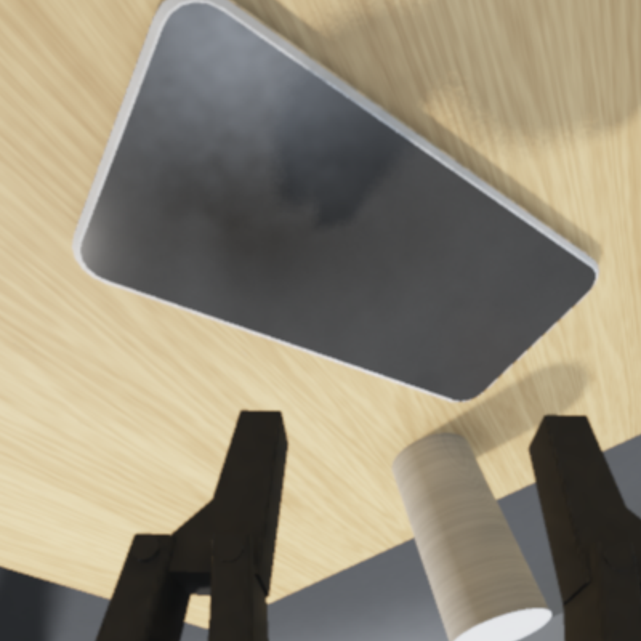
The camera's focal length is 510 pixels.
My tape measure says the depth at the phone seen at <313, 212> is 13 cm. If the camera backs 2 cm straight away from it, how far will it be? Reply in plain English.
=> It works out to 15 cm.
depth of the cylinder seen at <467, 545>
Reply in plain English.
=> 17.5 cm.
